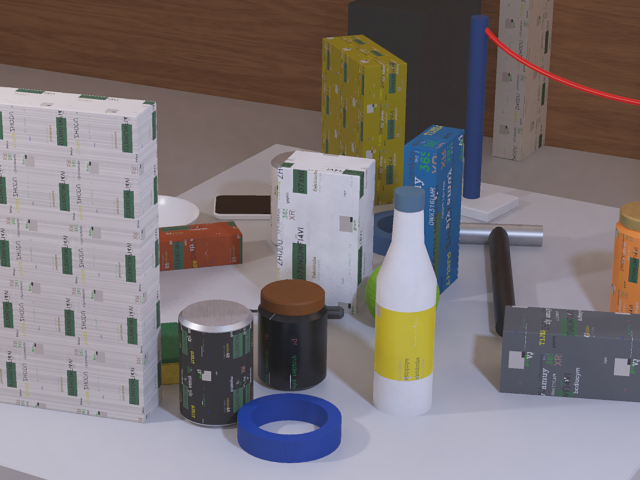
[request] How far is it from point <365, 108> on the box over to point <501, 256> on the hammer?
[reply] About 1 foot.
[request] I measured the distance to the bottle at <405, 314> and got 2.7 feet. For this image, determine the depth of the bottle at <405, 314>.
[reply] Based on your figure, 2.7 feet.
